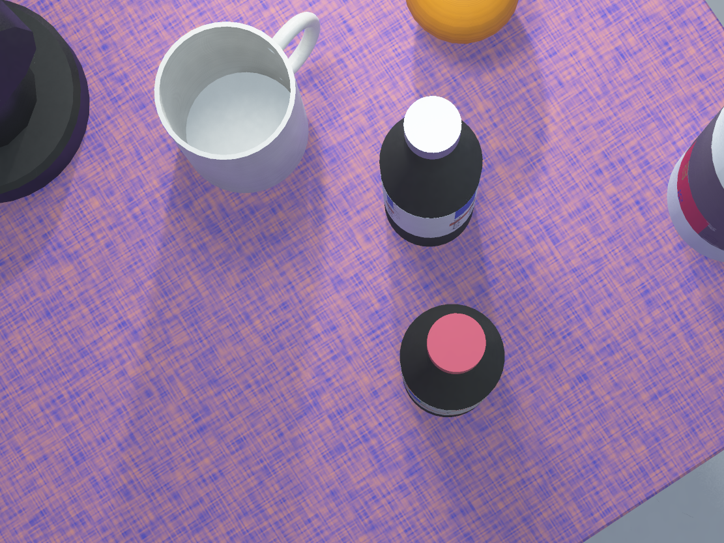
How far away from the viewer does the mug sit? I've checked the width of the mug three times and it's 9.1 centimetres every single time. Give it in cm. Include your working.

True span = 9.1 cm, as given
Edges: (154, 88), (303, 105)
Apparent span = √((303 − 154)² + (105 − 88)²) = 150 px
Focal length ≈ 1510 px
Distance = focal length × true span / apparent span = 1510 × 9.1 / 150 = 91.6 cm
